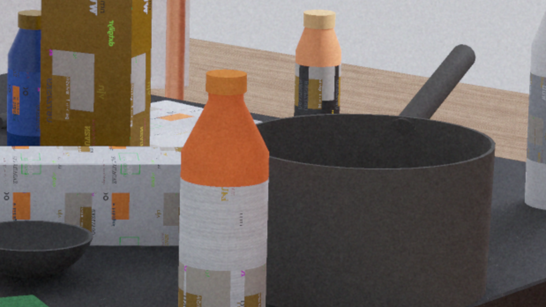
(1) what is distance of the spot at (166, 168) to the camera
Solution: Estimated at 2.6 m.
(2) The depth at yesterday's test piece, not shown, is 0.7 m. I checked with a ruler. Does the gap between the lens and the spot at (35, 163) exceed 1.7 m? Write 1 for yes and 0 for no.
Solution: 1
